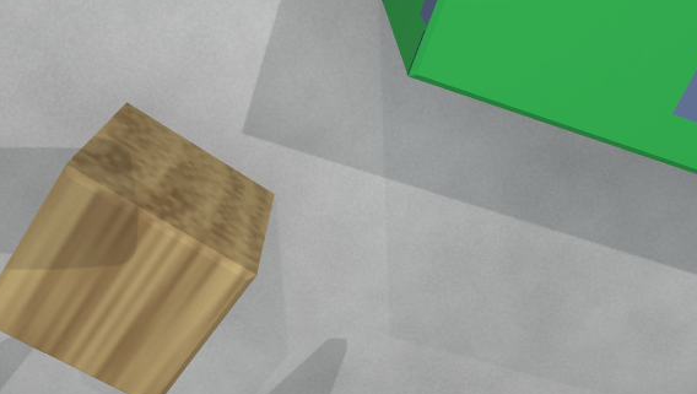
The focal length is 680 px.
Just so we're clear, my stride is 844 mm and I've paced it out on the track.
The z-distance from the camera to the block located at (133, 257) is 138 mm.
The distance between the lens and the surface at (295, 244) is 186 mm.
